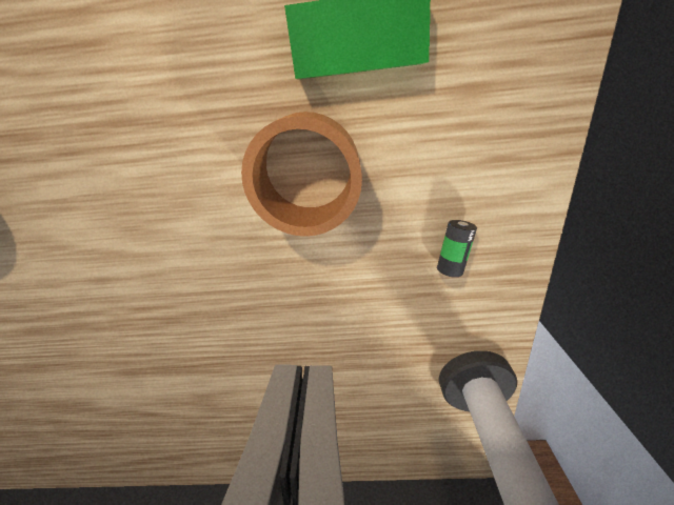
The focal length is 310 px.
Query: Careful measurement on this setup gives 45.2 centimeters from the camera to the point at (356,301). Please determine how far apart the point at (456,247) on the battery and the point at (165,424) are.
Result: about 61.4 centimeters
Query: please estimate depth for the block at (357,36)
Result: about 28.1 centimeters
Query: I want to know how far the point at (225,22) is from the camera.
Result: about 30.3 centimeters
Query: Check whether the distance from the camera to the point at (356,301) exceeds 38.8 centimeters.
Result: yes
